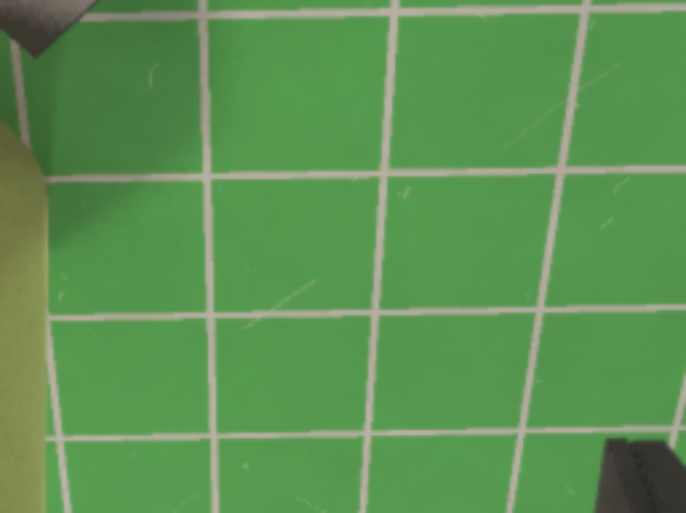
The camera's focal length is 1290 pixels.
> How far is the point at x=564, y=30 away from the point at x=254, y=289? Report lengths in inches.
3in.
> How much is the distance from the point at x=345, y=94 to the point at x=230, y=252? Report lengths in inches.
2in.
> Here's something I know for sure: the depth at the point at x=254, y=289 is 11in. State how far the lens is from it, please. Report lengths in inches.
11in.
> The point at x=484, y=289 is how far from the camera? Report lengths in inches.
11in.
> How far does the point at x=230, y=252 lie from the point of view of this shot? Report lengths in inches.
11in.
